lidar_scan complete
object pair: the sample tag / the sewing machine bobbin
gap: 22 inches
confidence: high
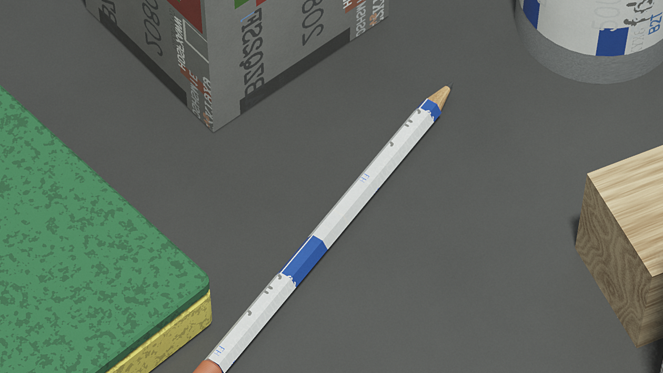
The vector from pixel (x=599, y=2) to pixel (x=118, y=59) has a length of 6.4 inches.
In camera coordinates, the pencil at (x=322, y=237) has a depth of 28 inches.
